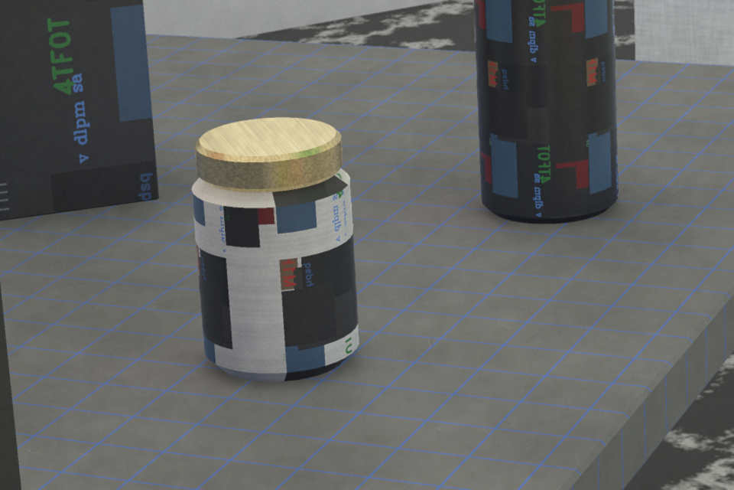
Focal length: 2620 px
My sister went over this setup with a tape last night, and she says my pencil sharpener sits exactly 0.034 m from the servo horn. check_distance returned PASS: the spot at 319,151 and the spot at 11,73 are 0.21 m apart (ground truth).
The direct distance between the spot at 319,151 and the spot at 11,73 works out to 0.21 m.
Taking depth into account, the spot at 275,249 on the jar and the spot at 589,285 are 0.13 m apart.
